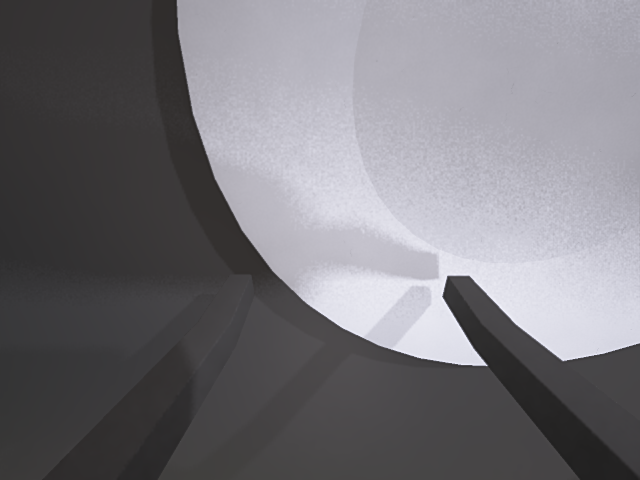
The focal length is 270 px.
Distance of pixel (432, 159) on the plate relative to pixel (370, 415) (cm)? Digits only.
17.3
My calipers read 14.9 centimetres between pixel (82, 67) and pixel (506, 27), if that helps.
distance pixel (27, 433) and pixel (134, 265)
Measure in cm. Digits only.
21
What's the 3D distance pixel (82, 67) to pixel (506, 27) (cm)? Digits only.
14.9
